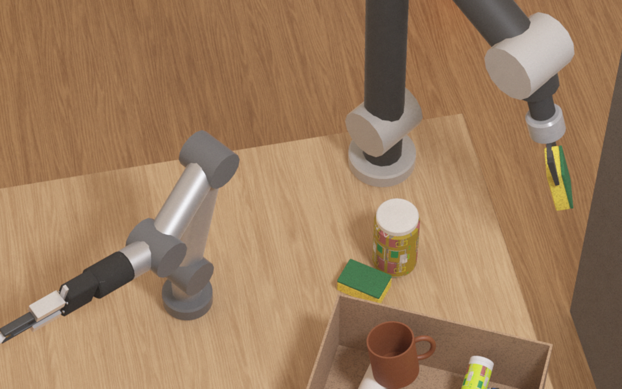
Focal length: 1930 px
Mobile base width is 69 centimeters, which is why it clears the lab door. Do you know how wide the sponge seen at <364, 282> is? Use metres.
0.07 metres
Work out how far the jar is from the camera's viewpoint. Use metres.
3.65 metres
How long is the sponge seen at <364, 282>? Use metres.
0.1 metres
